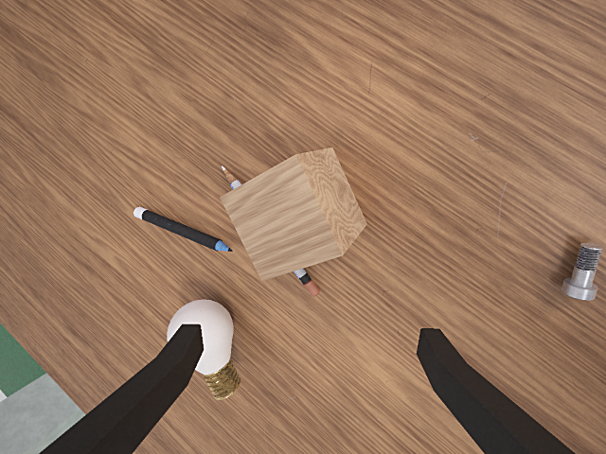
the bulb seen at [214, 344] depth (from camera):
9 inches.
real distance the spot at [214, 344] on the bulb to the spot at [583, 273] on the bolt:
9 inches.
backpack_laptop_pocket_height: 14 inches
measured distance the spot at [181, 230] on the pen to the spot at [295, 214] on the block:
6 inches.
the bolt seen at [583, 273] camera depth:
6 inches.
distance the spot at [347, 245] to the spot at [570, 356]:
5 inches.
